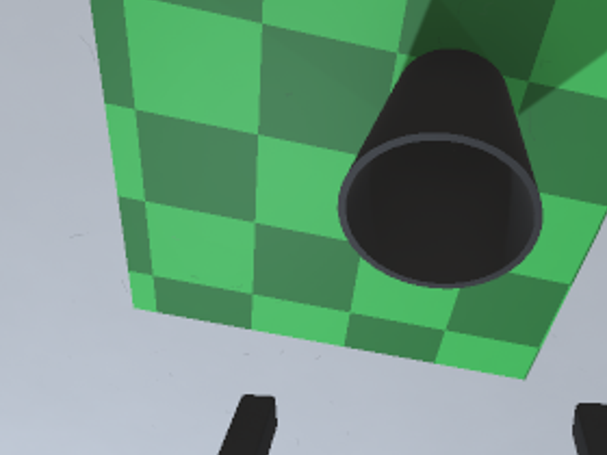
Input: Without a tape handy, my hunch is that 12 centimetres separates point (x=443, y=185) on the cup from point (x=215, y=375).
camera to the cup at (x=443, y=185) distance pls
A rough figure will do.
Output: About 30 centimetres
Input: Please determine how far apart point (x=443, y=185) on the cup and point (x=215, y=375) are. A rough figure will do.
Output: About 26 centimetres
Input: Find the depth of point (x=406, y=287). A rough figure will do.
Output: About 39 centimetres
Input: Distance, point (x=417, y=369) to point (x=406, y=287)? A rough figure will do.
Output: About 8 centimetres
